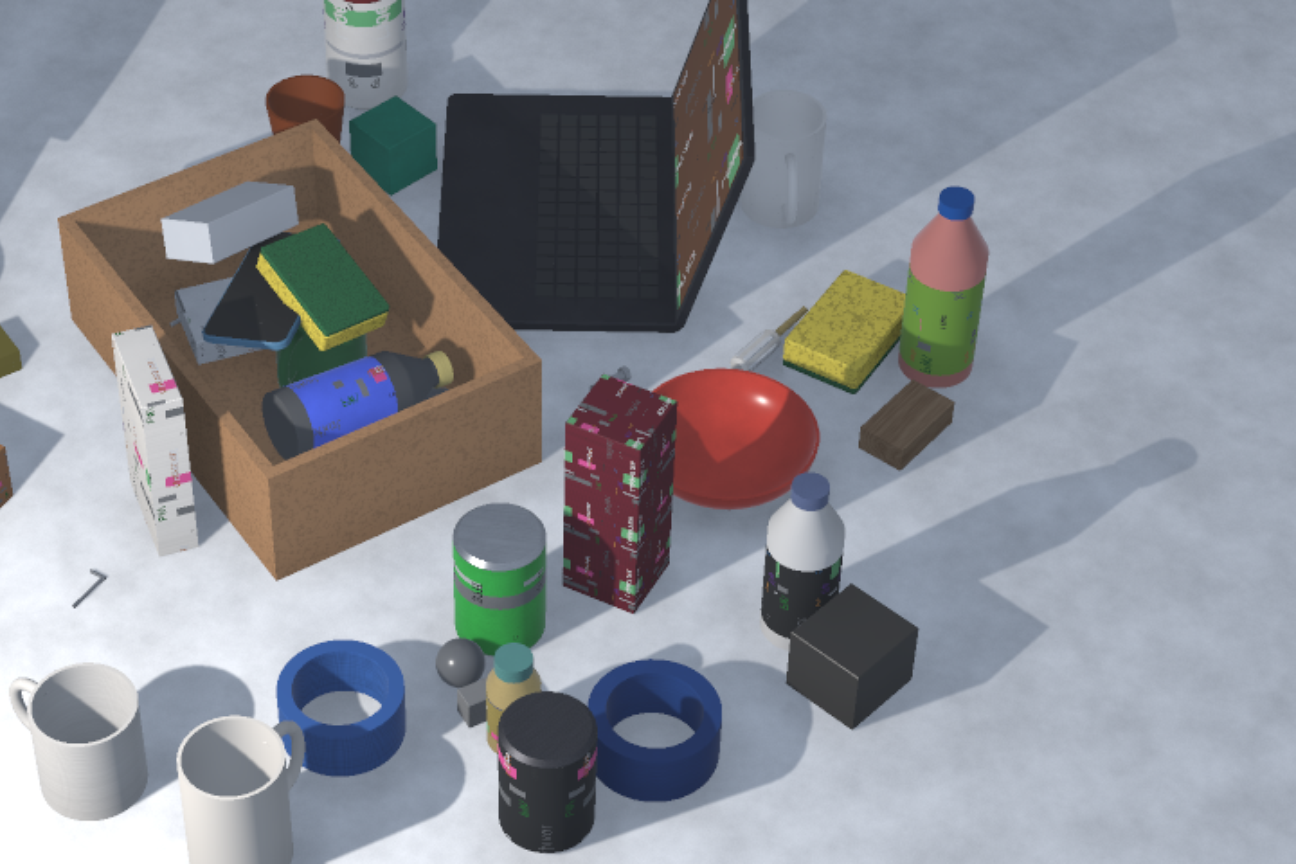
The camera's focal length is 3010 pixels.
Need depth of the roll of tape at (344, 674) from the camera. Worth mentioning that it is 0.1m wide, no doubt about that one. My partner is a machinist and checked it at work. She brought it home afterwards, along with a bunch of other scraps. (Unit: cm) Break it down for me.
True size = 10.0 cm (from the question)
Endpoints: (280, 713), (403, 702)
Apparent size = sqrt((403 - 280)^2 + (713 - 702)^2) = 123 px
Distance = focal length * true size / apparent size = 3010 * 10.0 / 123 = 244.7 cm
